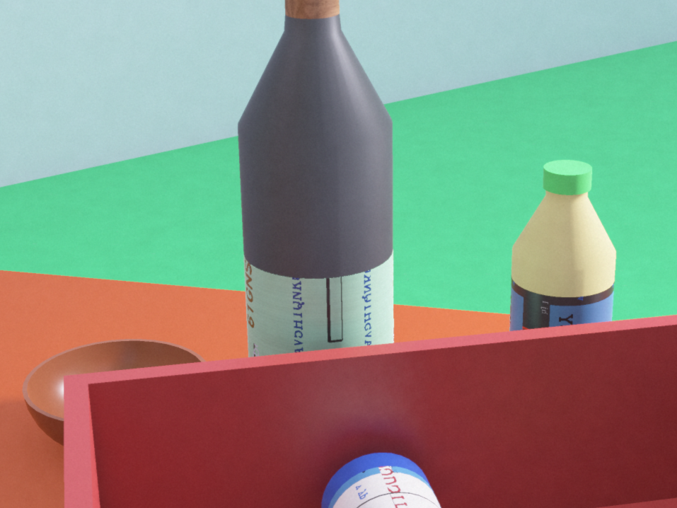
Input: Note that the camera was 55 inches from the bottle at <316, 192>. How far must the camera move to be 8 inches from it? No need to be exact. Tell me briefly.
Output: That would be 47 inches.
